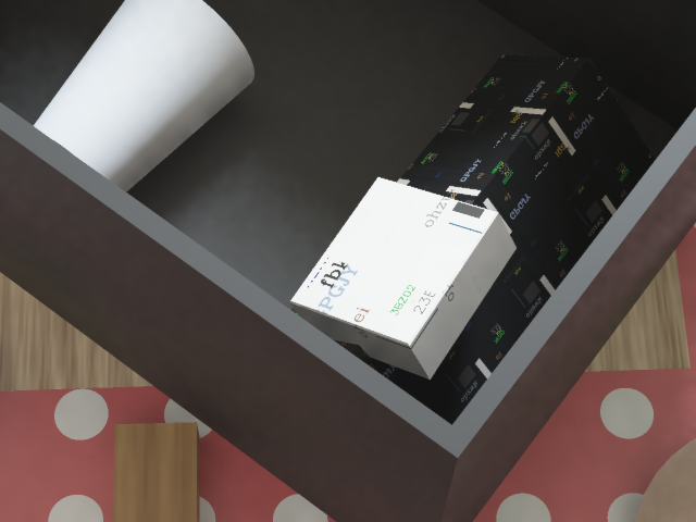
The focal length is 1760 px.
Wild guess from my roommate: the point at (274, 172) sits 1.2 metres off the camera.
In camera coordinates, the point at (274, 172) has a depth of 0.962 metres.
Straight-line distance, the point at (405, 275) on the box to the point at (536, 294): 0.1 metres.
